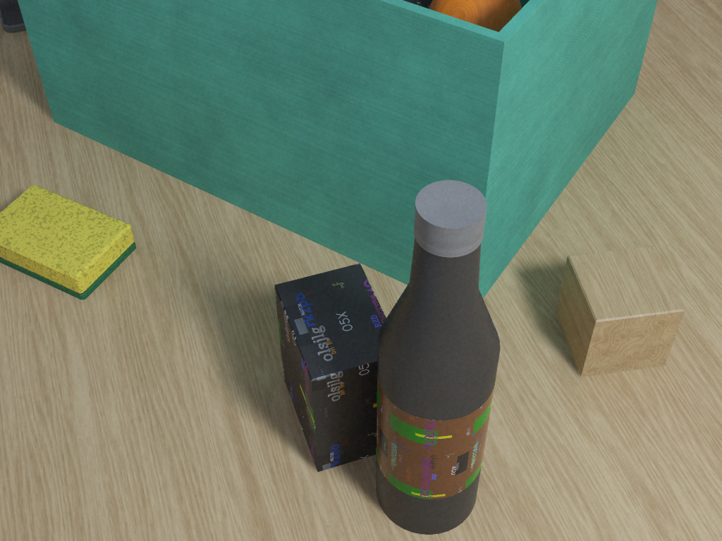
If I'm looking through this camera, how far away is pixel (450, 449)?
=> 488 millimeters
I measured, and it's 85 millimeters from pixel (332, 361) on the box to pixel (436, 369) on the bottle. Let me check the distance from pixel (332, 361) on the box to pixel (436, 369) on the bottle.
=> 85 millimeters
